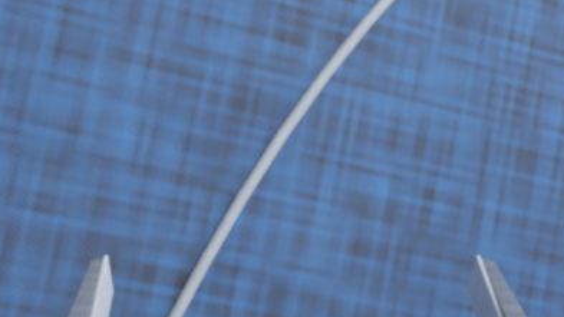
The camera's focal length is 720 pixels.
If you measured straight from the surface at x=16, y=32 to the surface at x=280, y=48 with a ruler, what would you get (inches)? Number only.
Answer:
3.6
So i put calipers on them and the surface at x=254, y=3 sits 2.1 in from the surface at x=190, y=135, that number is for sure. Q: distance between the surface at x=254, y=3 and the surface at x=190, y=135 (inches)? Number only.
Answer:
2.1
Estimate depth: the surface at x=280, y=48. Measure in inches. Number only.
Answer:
10.3
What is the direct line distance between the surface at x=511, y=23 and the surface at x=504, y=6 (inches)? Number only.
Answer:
0.3
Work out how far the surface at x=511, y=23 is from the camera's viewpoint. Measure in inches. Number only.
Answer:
11.3
